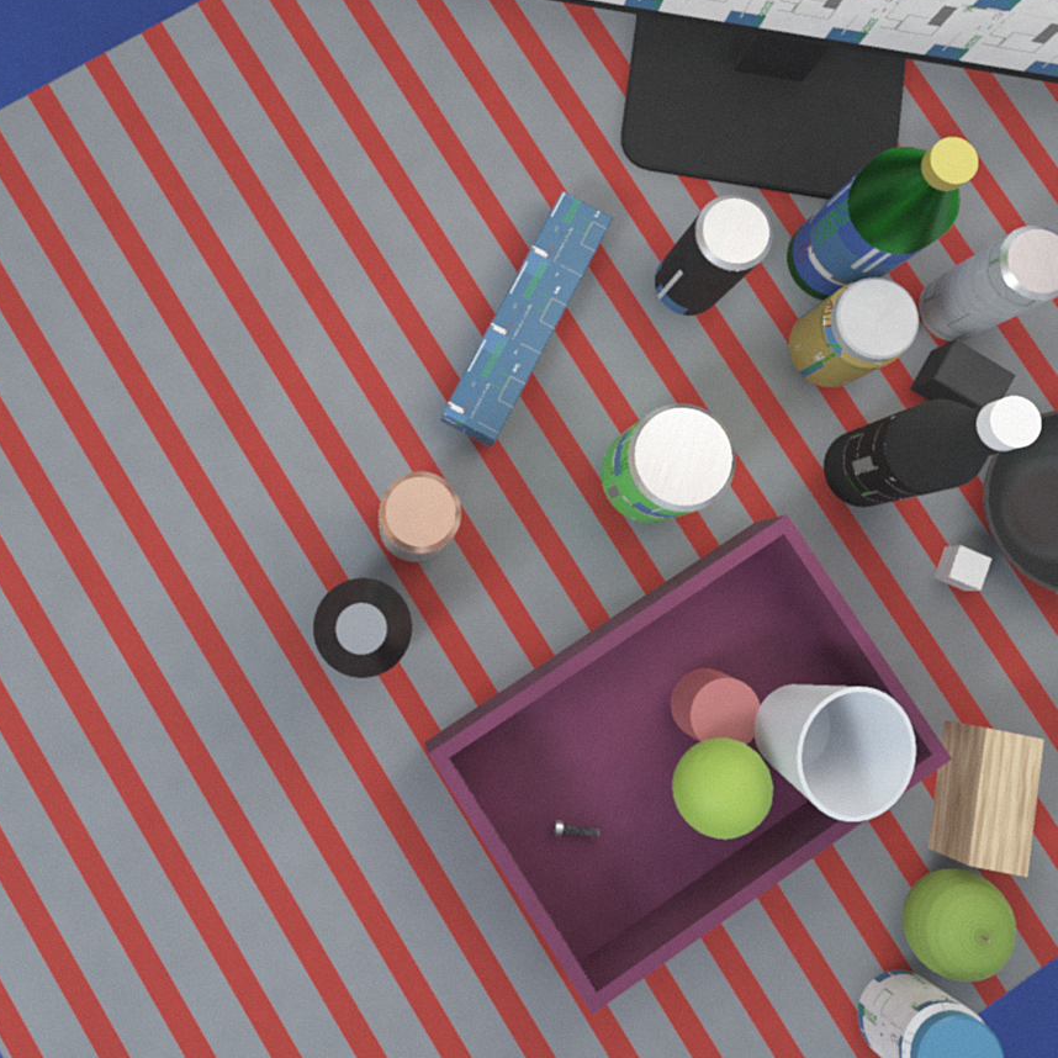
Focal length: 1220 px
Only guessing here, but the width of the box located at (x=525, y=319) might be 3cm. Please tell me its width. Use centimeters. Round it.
4
